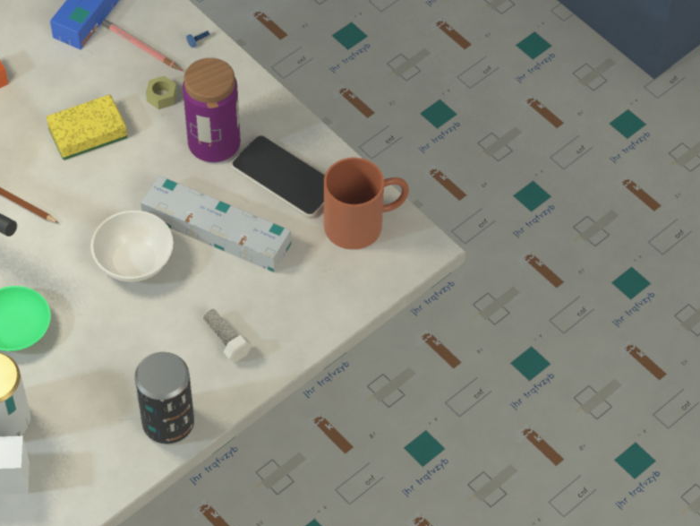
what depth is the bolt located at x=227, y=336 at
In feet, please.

8.4

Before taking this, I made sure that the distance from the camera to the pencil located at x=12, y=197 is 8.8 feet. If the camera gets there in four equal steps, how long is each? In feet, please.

2.2

